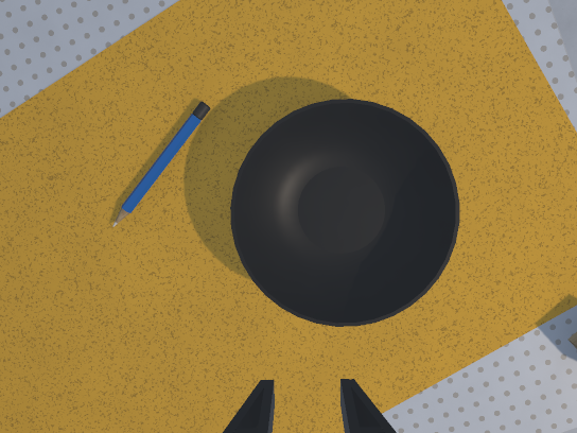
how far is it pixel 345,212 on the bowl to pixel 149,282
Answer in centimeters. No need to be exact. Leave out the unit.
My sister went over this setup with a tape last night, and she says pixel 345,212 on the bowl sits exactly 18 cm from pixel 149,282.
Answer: 18
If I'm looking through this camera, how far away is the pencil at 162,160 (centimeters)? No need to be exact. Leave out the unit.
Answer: 44
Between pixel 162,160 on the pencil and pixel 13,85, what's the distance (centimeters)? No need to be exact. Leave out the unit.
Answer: 15
